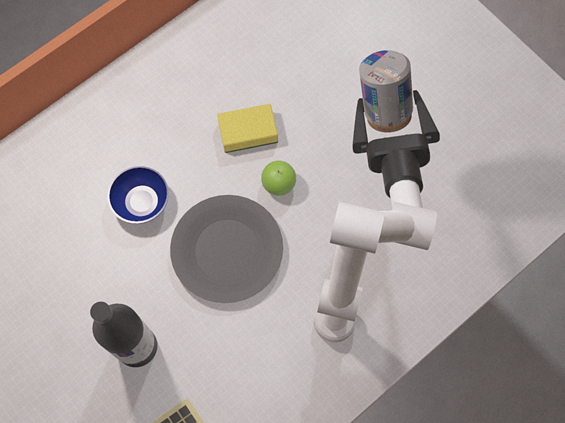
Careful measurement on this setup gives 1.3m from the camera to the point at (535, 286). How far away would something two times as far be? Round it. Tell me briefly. It works out to 2.6m.
